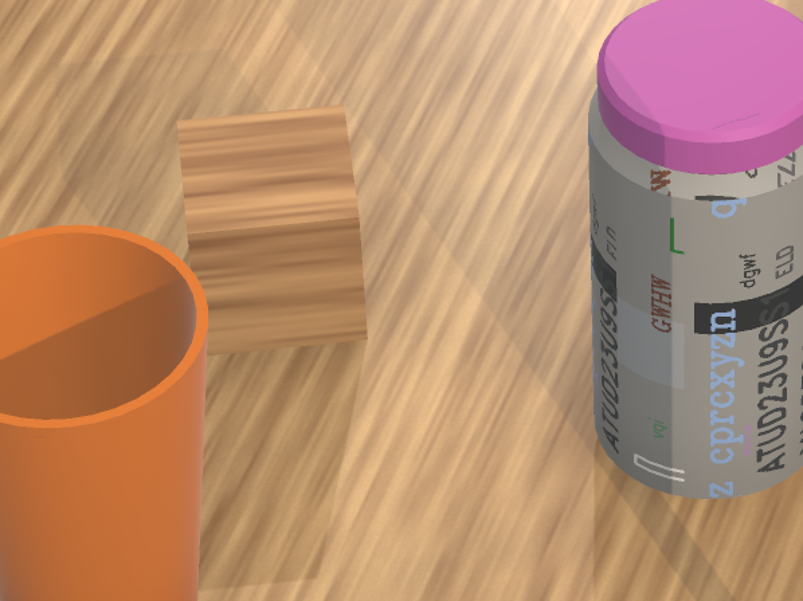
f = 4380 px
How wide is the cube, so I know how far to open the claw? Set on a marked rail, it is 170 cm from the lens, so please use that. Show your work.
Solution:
Depth = 170.0 cm (your figure)
Opposite edges: (189, 238), (358, 222)
Apparent size = √((358 − 189)² + (238 − 222)²) = 170 px
Physical size = depth × apparent size ÷ focal length = 170.0 × 170 ÷ 4380 = 6.6 cm
